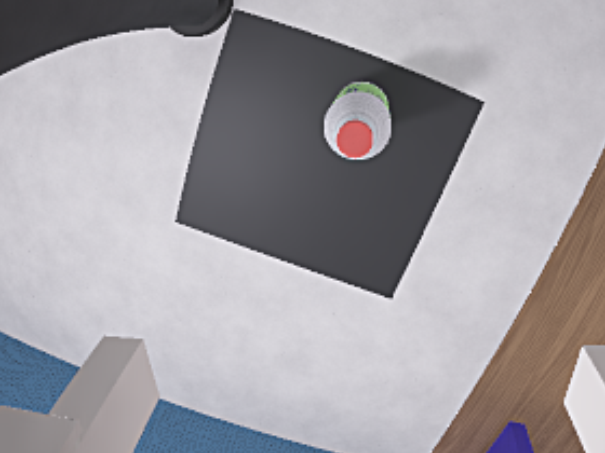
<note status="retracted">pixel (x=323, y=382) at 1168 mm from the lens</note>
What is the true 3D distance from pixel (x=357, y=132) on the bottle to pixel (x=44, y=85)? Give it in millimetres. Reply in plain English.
The segment joining pixel (x=357, y=132) on the bottle and pixel (x=44, y=85) has a length of 499 mm.
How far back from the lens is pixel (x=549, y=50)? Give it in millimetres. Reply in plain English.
The scene depth at pixel (x=549, y=50) is 505 mm.
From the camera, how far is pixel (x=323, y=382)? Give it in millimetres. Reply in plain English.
The camera sees pixel (x=323, y=382) at a depth of 741 mm.
